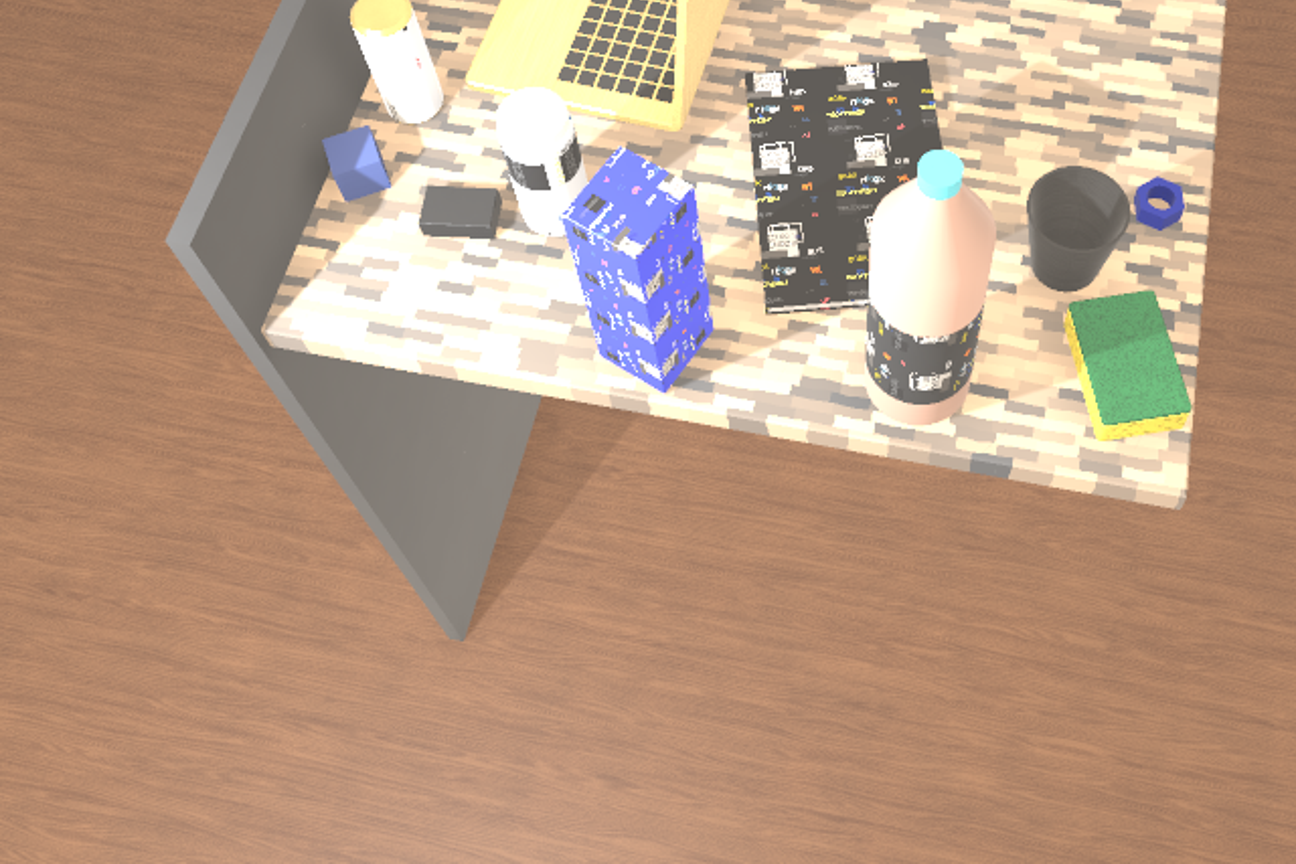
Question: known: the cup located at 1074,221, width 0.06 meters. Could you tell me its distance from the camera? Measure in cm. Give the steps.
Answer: Physical span ~ 6.0 cm, as given
Endpoints: (1029, 228), (1124, 228)
Span in pixels = 1124 - 1029 = 95 px
Focal length ~ 1540 px
Distance from the camera = focal length * physical span / span in pixels = 1540 * 6.0 / 95 = 97.3 cm
